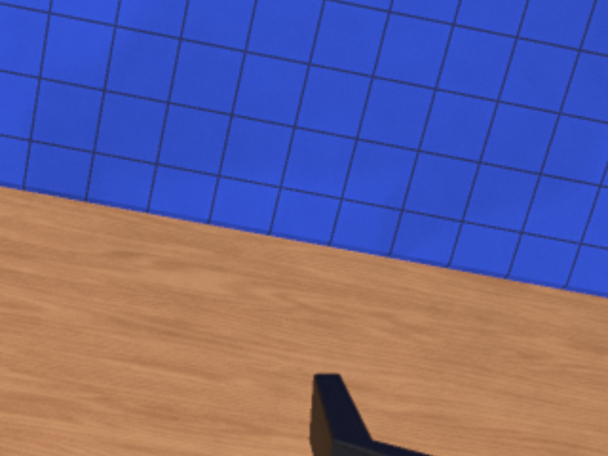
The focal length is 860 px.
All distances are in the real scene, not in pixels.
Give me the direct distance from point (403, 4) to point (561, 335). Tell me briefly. Straight line: 98.6 cm.
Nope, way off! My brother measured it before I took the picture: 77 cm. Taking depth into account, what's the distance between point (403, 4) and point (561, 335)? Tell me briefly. Straight line: 77 cm.
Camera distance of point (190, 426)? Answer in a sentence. That's 86 cm.
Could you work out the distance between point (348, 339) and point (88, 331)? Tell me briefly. 25.1 cm
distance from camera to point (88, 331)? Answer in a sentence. It's 81.2 cm away.
